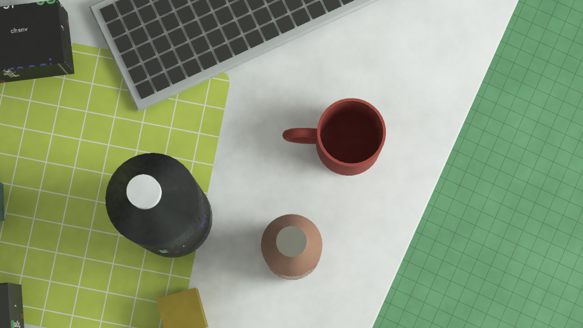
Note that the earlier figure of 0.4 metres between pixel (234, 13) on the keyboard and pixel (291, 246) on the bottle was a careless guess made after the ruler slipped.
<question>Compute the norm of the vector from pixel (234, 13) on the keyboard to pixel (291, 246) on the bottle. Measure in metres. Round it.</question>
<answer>0.3 metres</answer>
